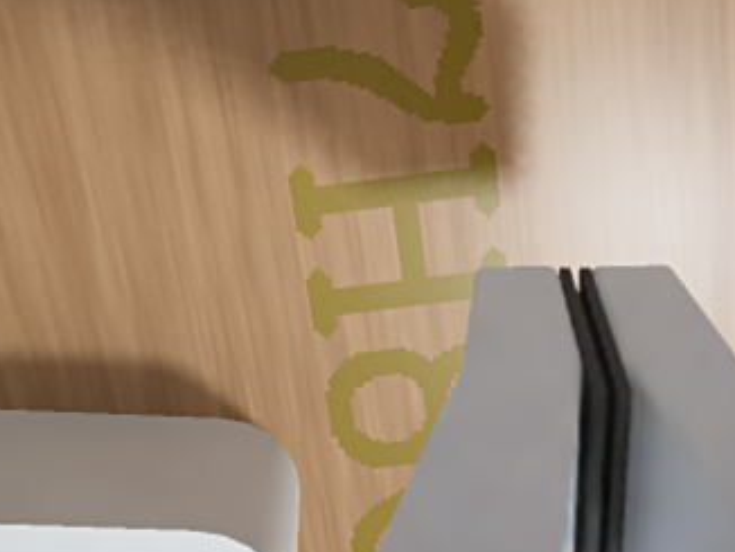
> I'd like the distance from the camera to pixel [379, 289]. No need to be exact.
roughly 0.15 m
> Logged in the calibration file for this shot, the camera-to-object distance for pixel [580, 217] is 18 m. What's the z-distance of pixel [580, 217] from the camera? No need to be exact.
18 m can't be right. It looks like about 0.15 m.
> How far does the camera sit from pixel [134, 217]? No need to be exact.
roughly 0.15 m
